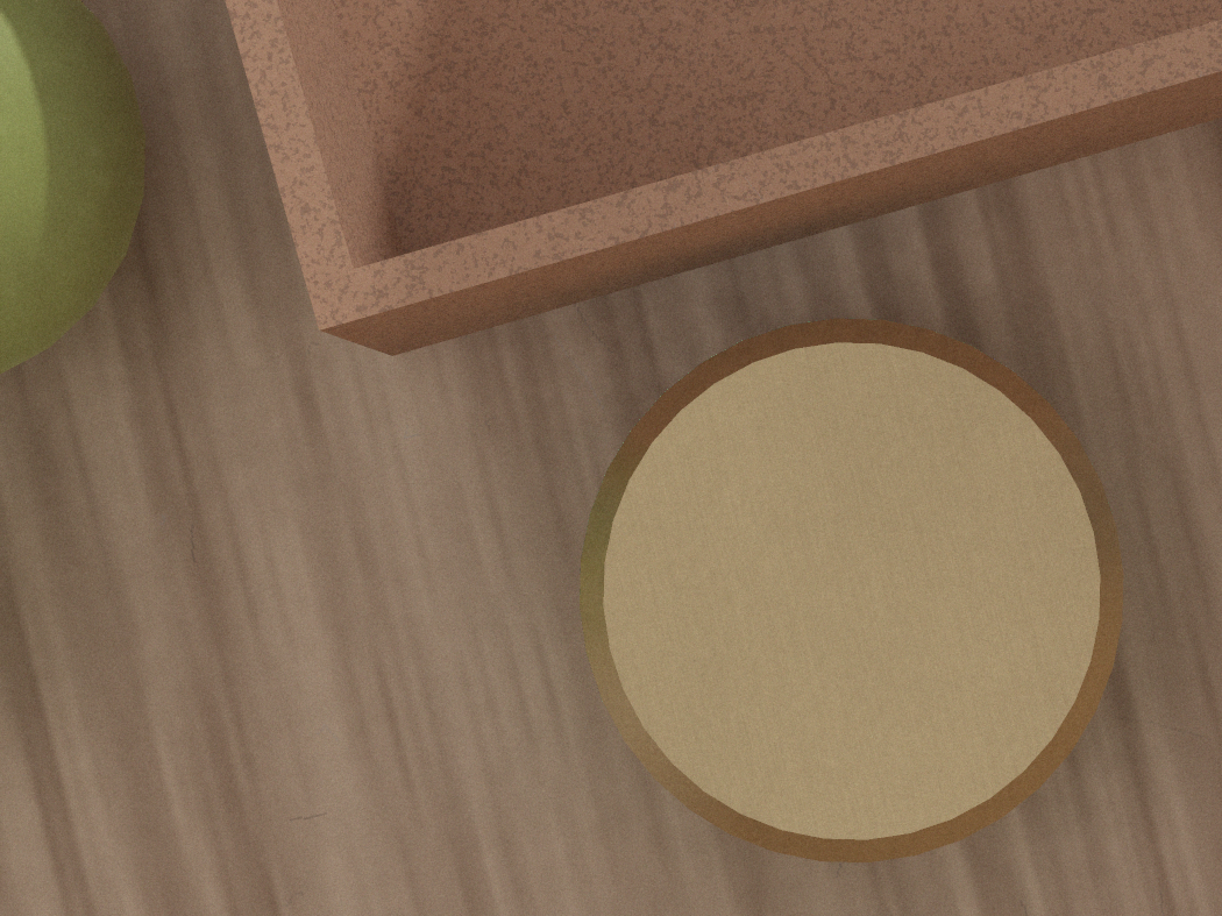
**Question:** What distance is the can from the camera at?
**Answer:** 470 millimeters.

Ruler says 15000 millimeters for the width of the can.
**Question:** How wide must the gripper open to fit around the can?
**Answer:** About 84 millimeters, going by the photo. Is 15000 millimeters a typo?

